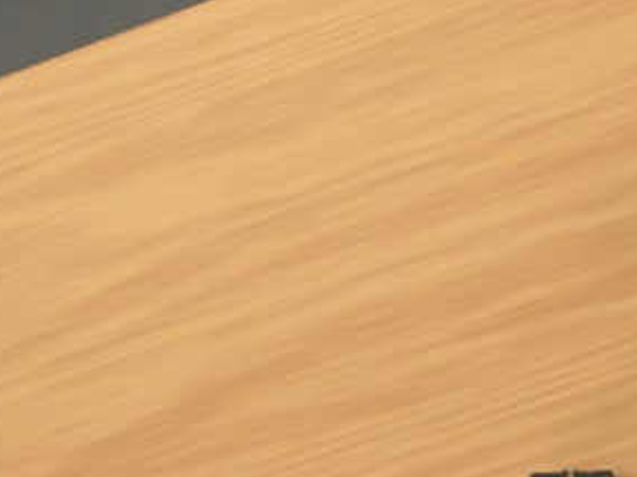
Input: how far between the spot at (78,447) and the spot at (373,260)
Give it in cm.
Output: 6.1
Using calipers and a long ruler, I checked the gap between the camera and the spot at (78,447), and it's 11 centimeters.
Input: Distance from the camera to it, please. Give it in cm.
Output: 11
